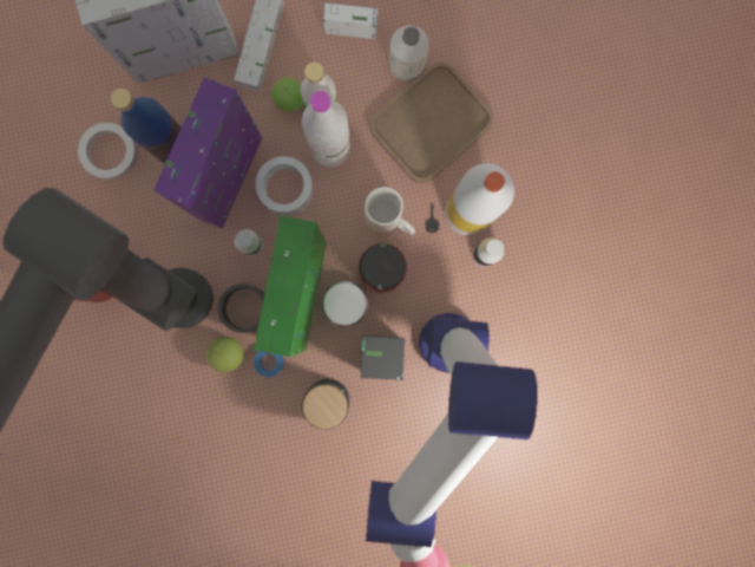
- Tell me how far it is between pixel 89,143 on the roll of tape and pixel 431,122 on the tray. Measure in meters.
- 0.653 meters.
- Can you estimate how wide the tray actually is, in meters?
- 0.203 meters.
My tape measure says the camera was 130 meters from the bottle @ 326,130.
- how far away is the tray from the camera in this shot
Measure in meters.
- 1.439 meters.
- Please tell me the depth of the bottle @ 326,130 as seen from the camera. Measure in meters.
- I think there's been a mix-up: it looks like 1.219 meters, not 130 meters.
